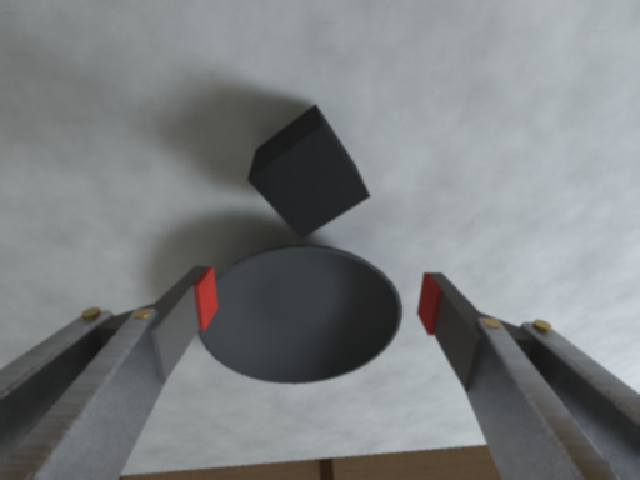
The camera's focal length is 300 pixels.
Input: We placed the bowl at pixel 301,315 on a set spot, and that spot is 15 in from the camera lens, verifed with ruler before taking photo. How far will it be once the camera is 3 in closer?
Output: 12 in
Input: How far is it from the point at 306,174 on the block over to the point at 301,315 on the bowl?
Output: About 8.7 in
